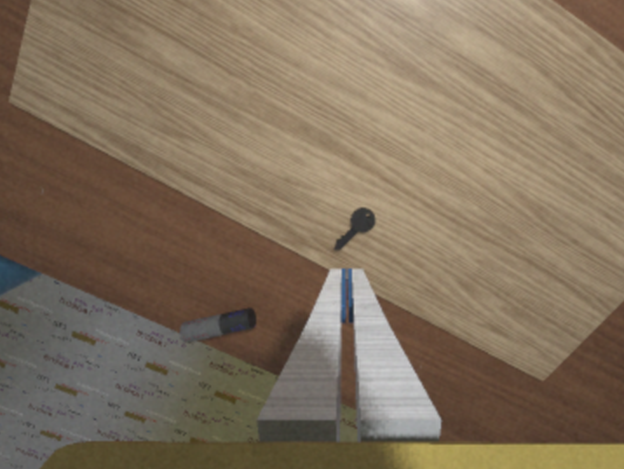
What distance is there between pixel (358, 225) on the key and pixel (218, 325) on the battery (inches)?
about 6 inches
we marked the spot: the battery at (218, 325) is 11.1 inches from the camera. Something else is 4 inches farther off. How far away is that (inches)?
15.1 inches
